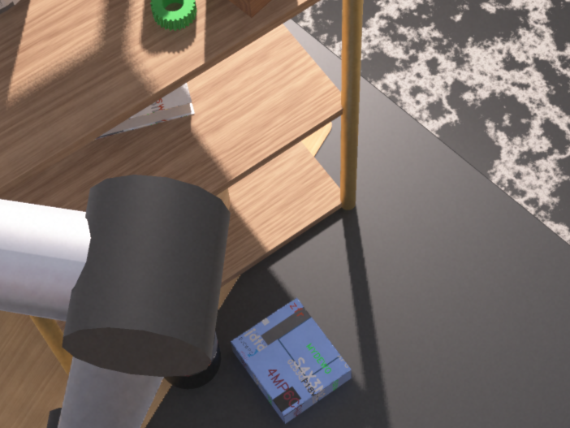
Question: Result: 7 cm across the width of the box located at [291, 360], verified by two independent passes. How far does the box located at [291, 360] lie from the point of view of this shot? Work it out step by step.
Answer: Real size = 7.0 cm, as given
Edge pixels: (256, 384), (324, 335)
Size in the image = sqrt((324 - 256)**2 + (384 - 335)**2) = 84 px
Focal length ~ 1250 px
Distance from the camera = focal length * real size / size in the image = 1250 * 7.0 / 84 = 104.2 cm
